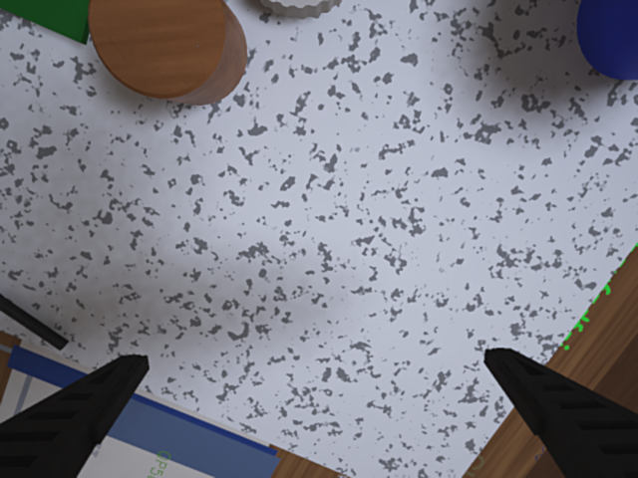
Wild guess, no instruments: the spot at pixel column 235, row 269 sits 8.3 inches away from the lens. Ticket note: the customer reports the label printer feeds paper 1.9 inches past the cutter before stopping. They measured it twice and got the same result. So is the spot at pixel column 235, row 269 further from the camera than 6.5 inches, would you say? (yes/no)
yes
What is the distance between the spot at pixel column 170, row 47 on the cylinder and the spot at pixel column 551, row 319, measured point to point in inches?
approx. 8.7 inches
